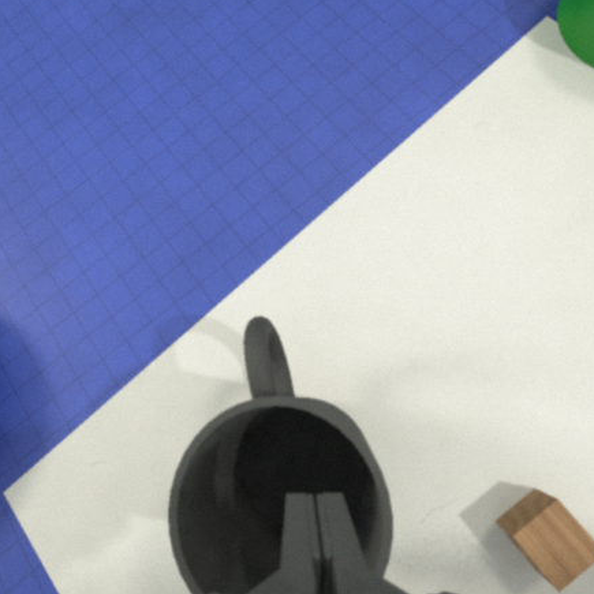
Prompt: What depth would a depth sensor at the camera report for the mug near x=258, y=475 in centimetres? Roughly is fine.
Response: Close to 24cm.

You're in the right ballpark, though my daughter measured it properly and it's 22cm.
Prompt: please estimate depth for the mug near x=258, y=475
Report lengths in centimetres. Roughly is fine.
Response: 22cm from the camera.

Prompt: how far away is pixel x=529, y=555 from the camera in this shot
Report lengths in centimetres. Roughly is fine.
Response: The depth is 19cm.

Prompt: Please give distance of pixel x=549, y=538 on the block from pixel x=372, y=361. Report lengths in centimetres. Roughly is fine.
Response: Straight line: 10cm.

